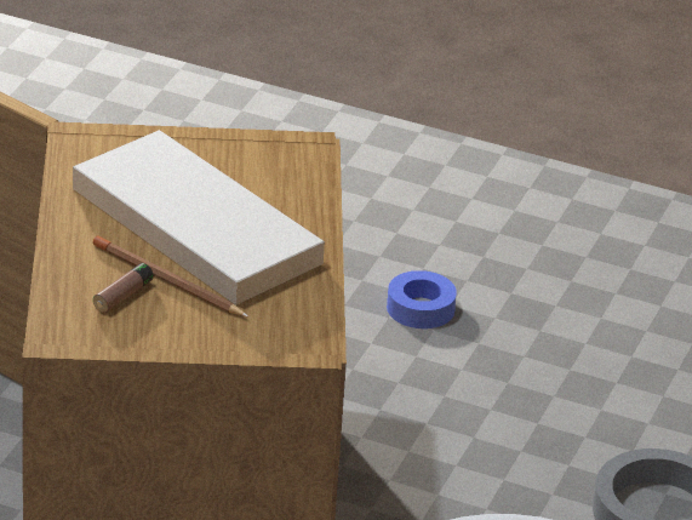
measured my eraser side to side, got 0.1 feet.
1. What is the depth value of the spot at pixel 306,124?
Its depth is about 9.3 feet.
